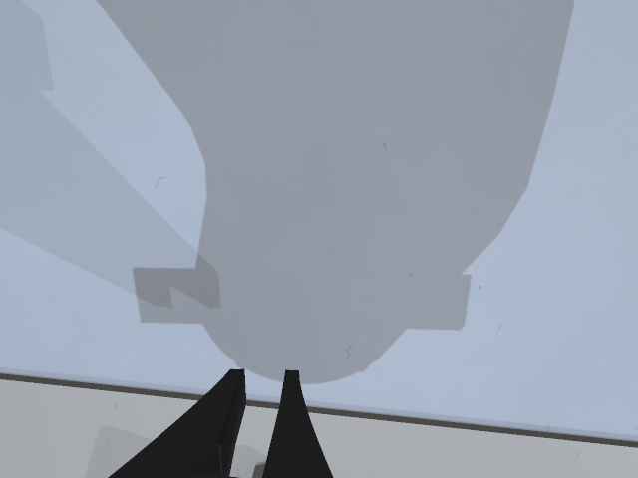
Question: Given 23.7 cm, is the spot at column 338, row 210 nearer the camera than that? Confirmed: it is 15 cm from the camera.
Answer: yes

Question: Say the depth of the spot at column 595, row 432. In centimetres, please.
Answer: In camera coordinates, the spot at column 595, row 432 has a depth of 18 cm.

